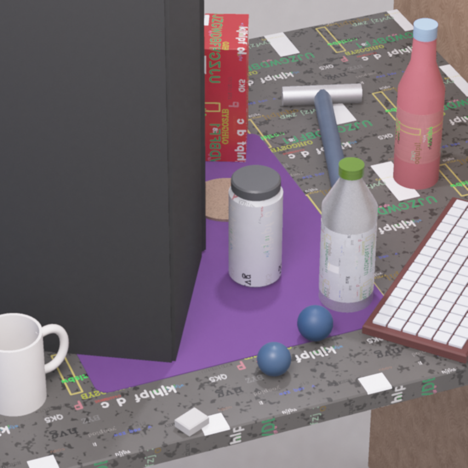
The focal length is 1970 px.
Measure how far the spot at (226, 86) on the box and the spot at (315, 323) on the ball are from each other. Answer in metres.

Just about 0.42 m.

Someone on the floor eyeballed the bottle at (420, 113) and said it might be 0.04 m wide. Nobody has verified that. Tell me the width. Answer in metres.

About 0.06 m across.

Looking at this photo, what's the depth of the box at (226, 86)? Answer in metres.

It's roughly 2.58 m from the lens.

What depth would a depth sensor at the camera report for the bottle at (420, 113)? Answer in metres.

I'd estimate 2.52 m.

